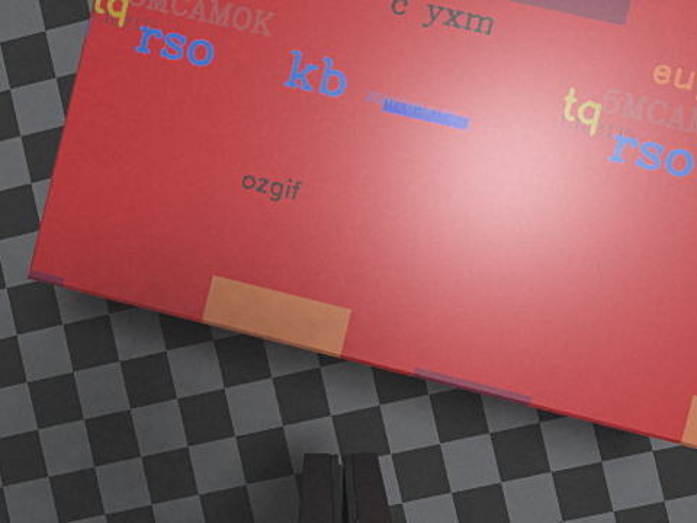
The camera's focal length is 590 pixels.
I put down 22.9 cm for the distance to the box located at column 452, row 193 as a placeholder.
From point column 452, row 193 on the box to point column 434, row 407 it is 6.7 cm.
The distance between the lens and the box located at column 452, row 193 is 11.4 cm.
